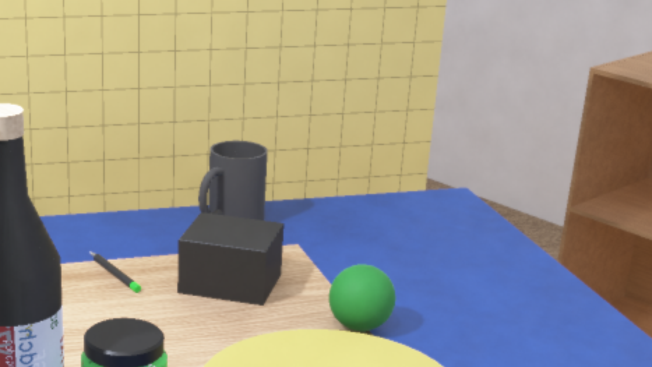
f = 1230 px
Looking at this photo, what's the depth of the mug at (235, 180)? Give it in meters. ~1.43 metres.
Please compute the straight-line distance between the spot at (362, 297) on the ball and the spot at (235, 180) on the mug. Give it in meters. ~0.3 metres.
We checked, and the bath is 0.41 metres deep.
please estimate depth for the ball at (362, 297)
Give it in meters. ~1.2 metres.
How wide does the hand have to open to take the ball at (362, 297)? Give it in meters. ~0.06 metres.
